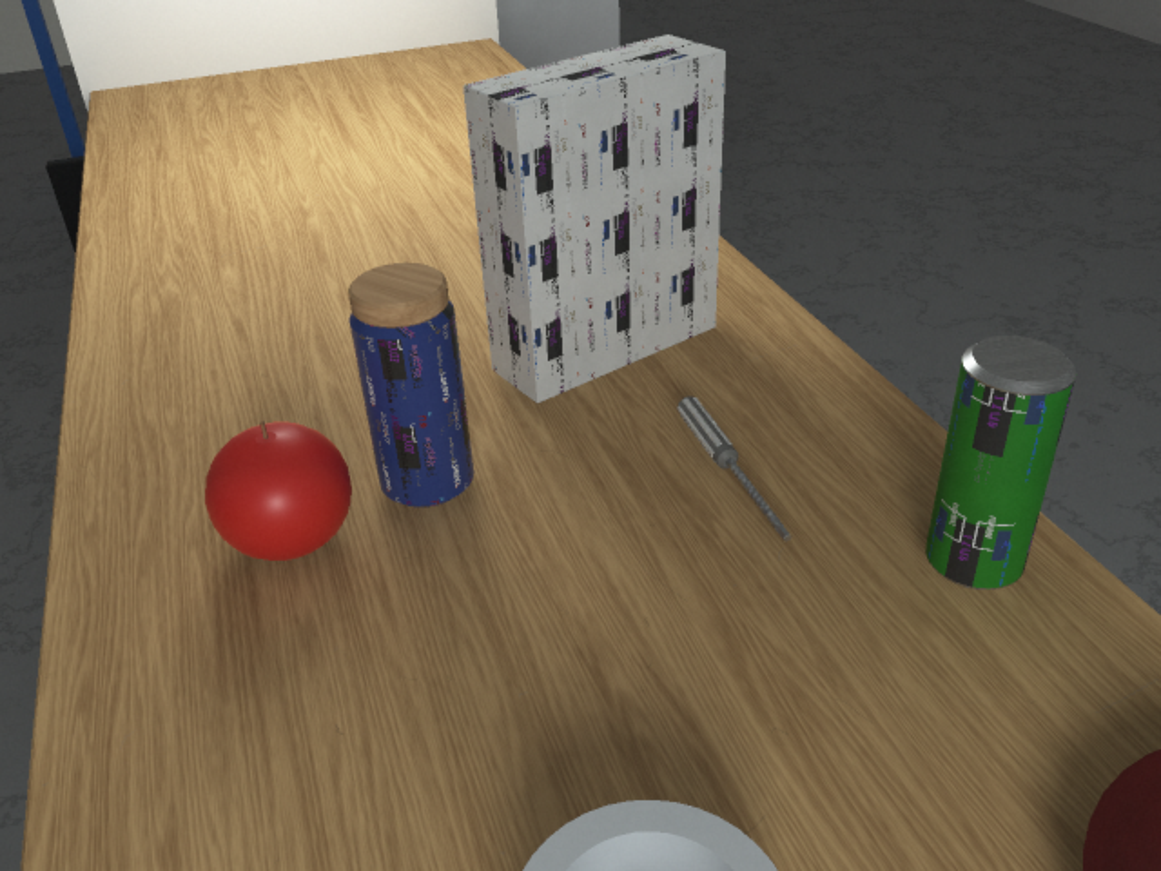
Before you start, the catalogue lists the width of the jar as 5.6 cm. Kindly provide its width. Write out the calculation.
True size ≈ 5.6 cm (as stated)
No estimate is needed, so the answer is 5.6 cm.
